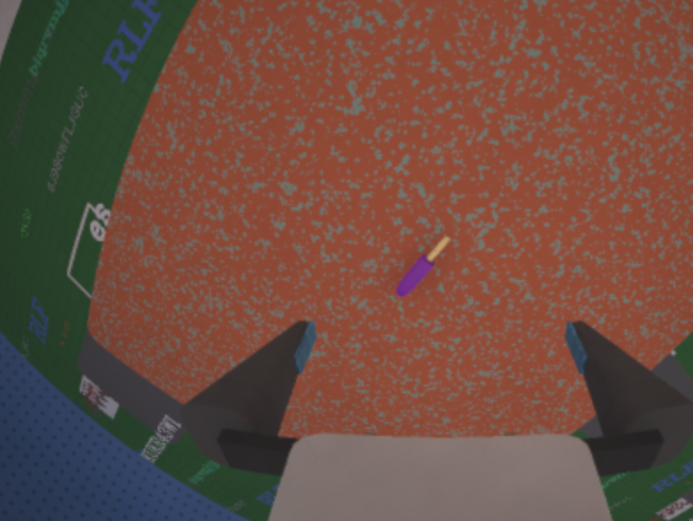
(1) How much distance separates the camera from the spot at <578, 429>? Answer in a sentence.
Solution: The spot at <578, 429> sits about 27.8 cm away.
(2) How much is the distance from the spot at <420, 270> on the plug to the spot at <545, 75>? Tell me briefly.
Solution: Roughly 12.3 cm in a straight line.
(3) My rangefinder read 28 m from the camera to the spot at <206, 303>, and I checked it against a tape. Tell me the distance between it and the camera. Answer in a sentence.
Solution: 28 m can't be right. It looks like about 28 cm.
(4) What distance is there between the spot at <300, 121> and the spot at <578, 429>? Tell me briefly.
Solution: roughly 30.1 cm
